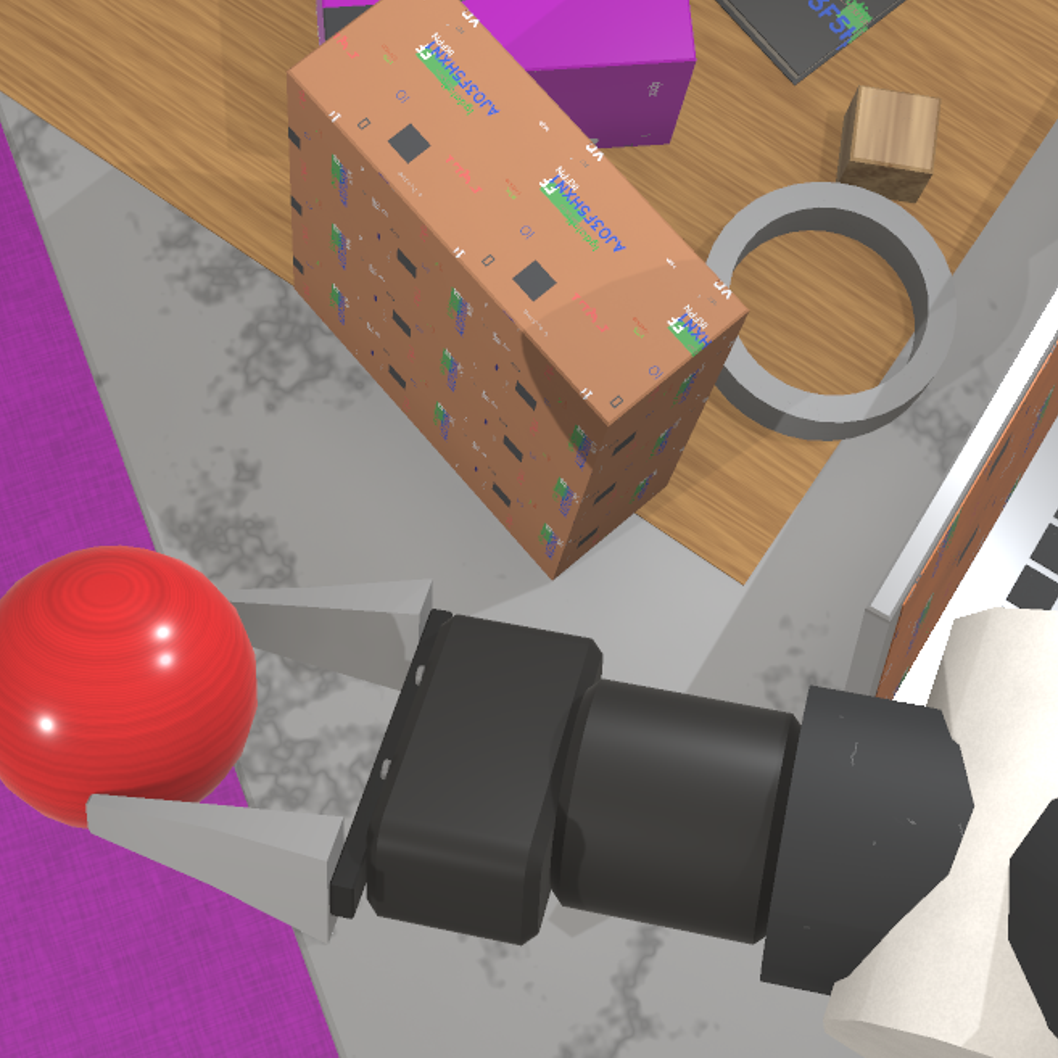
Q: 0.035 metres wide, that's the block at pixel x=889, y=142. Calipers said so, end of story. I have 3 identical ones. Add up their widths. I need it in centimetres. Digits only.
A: 10.5
